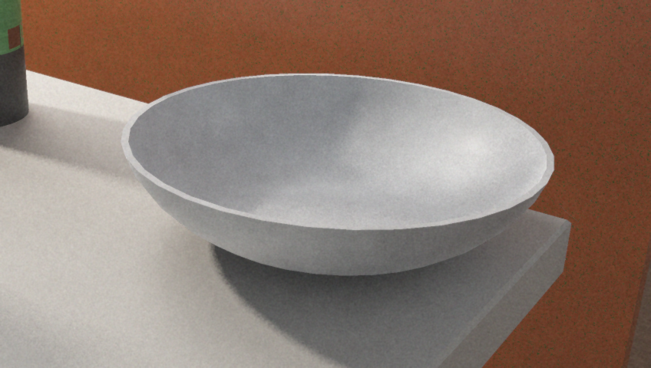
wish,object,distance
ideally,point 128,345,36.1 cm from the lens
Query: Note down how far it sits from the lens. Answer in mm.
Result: 325 mm
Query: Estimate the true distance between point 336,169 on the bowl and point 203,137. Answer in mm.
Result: 68 mm
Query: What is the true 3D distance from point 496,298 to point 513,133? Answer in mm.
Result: 94 mm
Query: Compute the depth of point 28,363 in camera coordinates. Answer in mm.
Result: 313 mm
